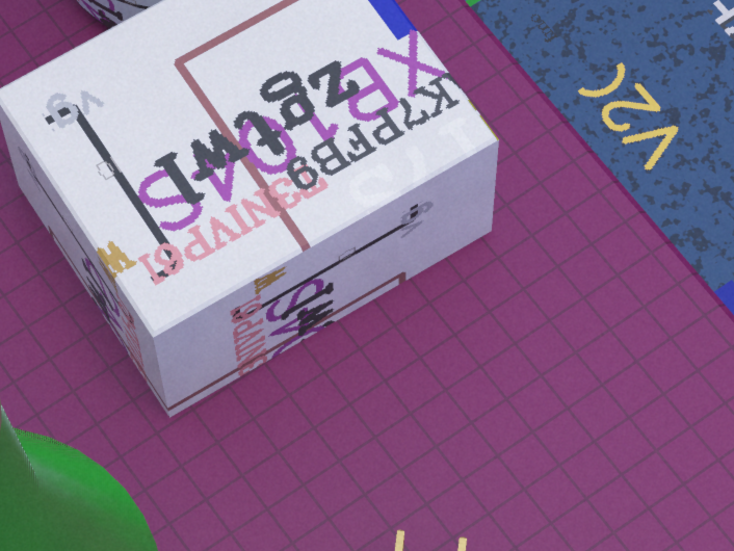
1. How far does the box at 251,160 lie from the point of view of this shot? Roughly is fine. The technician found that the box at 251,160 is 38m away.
I think there's been a mix-up: it looks like 0.54m, not 38m.
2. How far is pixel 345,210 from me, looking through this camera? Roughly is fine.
Close to 0.53m.
